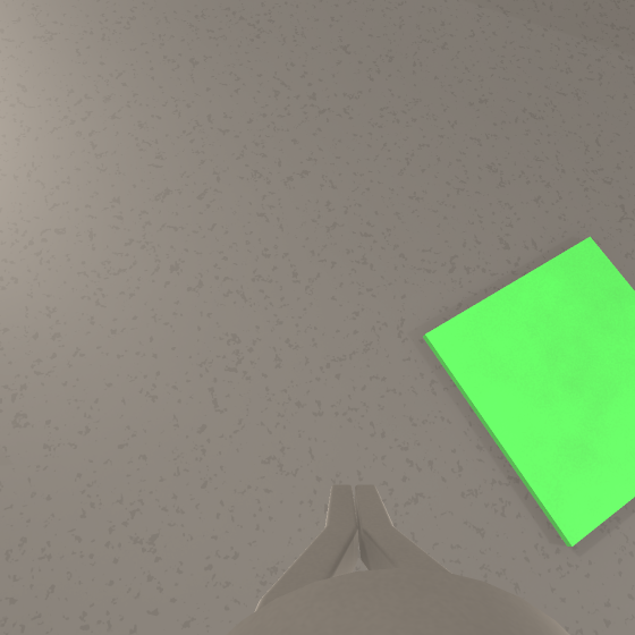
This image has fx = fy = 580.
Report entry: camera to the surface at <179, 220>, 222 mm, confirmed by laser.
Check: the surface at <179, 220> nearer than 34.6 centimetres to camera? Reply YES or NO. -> YES.
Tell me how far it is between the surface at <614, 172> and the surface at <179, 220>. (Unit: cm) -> 19 centimetres.
